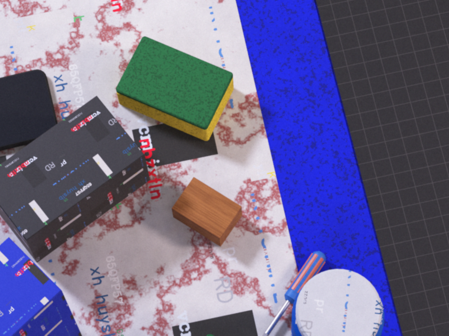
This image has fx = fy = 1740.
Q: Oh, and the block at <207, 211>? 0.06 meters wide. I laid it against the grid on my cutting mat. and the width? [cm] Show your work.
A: Real size: about 6.0 cm, as given
There's nothing to calculate: the width is 6.0 cm.
